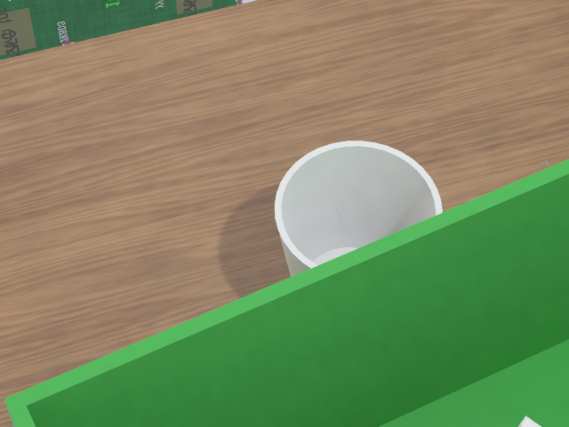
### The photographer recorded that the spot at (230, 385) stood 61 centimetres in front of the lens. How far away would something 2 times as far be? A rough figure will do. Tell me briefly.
That would be 122 centimetres.

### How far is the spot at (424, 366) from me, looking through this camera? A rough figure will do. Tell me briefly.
69 centimetres from the camera.

